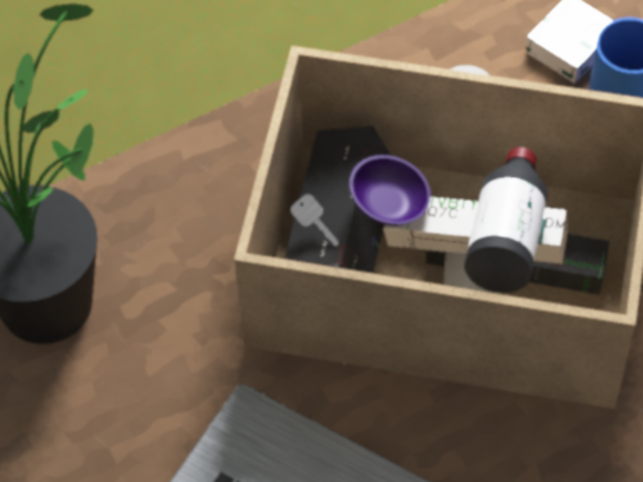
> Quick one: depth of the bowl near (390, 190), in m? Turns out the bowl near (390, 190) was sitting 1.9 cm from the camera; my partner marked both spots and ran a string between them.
Roughly 1.89 m. The 1.9 cm figure must have the wrong number or unit.
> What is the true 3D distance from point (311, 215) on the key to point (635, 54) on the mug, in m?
0.43 m
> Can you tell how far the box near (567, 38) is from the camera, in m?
2.08 m
